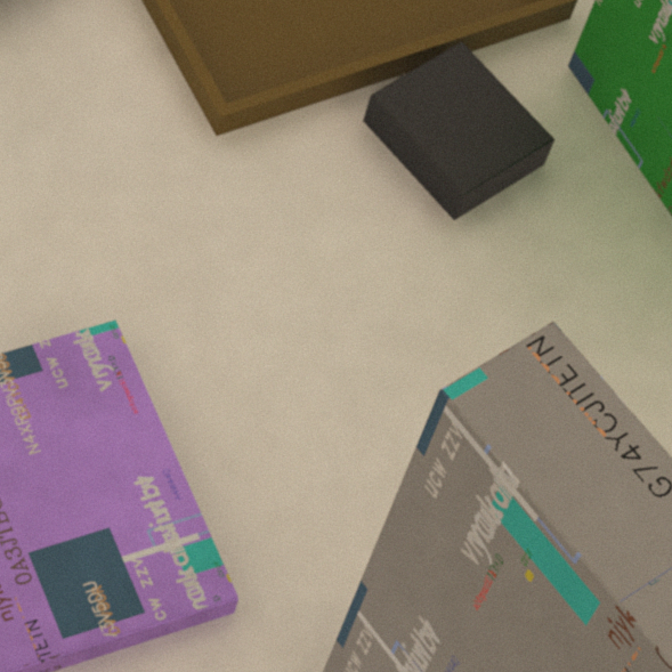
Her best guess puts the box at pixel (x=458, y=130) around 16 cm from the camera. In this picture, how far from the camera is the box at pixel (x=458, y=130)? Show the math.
True size ≈ 7.8 cm
Edge pixels: (407, 74), (509, 185)
Size in the image = √((509 − 407)² + (185 − 74)²) = 151 px
Focal length ≈ 2650 px
Depth = focal length × true size / size in the image = 2650 × 7.8 / 151 = 136.9 cm
